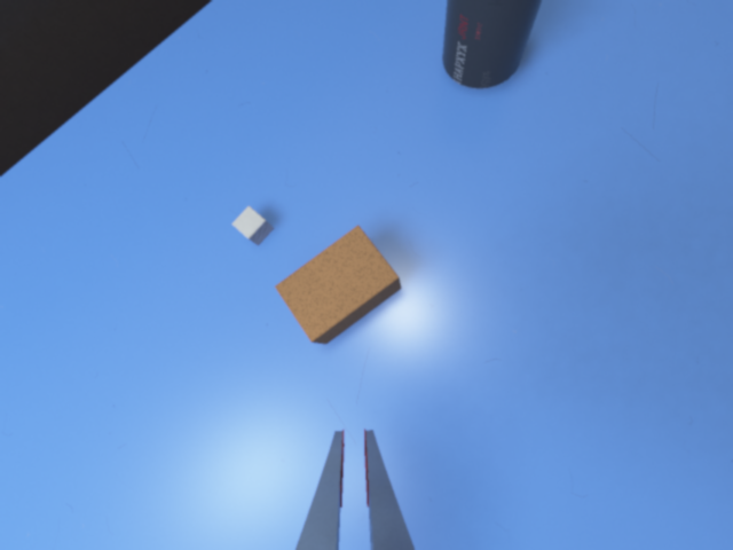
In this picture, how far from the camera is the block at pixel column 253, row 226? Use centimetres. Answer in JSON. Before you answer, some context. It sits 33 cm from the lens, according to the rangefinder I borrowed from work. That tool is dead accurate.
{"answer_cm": 33}

